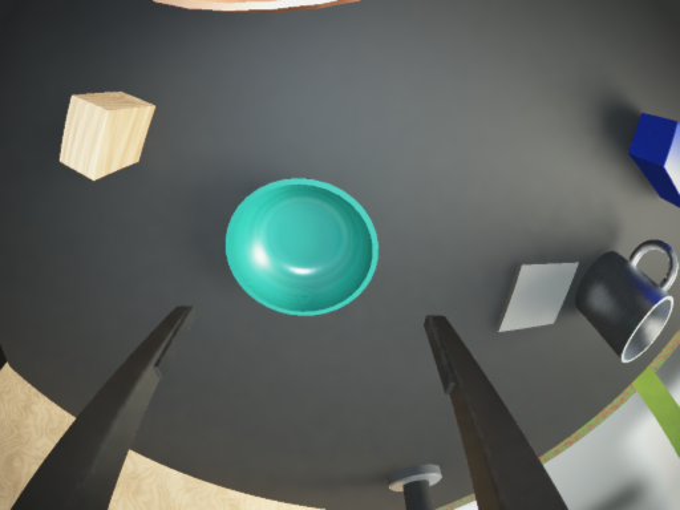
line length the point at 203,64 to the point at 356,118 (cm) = 9.6
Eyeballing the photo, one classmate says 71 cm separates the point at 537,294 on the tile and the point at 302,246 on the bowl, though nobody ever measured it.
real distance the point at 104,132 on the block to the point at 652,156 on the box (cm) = 36.3
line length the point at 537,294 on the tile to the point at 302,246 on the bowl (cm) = 19.6
